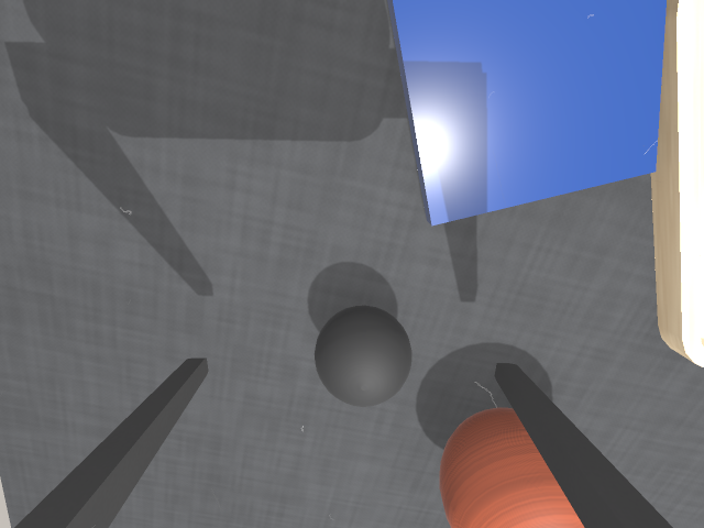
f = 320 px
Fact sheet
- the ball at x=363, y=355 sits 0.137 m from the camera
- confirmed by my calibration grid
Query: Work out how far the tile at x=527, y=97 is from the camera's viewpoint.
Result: That's 0.132 m.
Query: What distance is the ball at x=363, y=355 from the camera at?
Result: Depth: 0.137 m.
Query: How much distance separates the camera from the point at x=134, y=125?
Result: That's 0.149 m.
